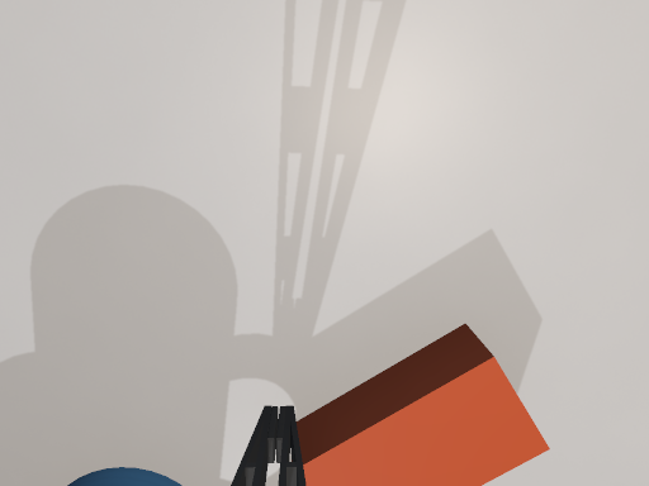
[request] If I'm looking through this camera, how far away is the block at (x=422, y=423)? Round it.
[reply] The range from the camera to the block at (x=422, y=423) is 5 inches.
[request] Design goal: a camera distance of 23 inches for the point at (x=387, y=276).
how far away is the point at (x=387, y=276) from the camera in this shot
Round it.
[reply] Relative to the camera, the point at (x=387, y=276) sits at a depth of 6 inches.
